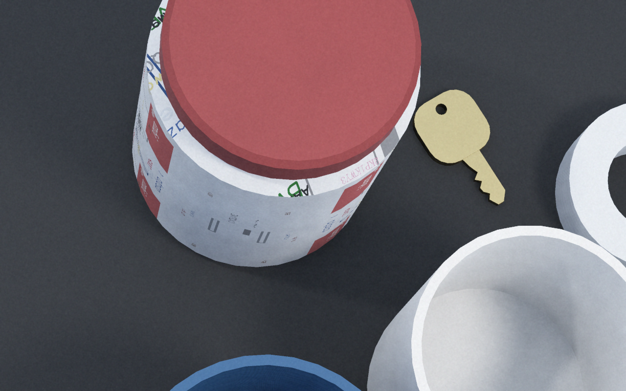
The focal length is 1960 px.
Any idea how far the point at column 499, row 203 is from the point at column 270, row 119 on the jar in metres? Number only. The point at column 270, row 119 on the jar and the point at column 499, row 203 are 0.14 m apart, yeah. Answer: 0.14
